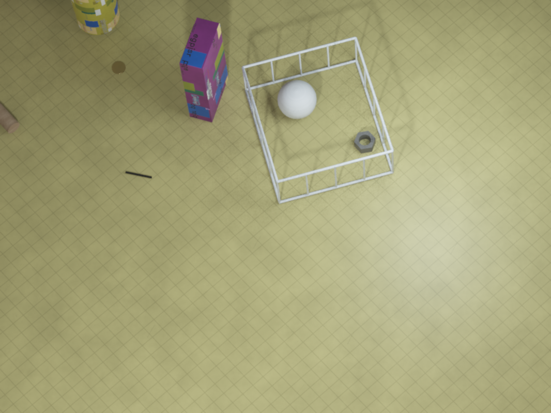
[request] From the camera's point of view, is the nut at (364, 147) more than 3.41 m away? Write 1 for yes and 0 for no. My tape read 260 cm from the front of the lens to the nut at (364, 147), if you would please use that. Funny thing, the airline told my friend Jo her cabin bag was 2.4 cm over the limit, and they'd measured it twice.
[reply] 0.
